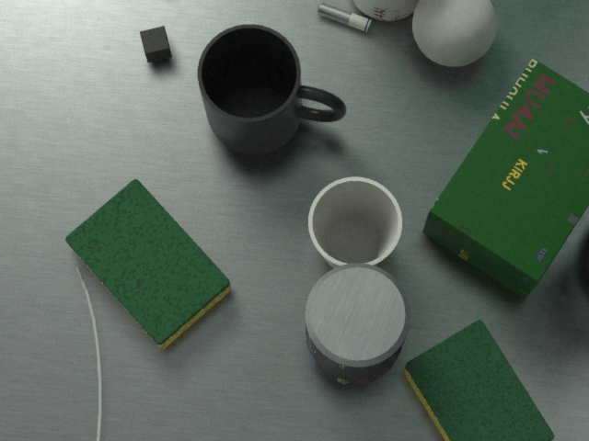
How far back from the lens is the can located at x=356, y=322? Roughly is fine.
0.98 meters
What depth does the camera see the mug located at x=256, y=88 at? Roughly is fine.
1.14 meters
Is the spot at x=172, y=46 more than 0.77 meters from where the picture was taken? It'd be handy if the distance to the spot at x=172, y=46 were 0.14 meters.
yes
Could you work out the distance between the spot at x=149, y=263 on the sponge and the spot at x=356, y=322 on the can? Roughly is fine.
0.19 meters
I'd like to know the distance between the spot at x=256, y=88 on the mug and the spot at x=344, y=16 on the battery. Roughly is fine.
0.09 meters
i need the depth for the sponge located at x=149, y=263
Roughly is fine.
1.08 meters
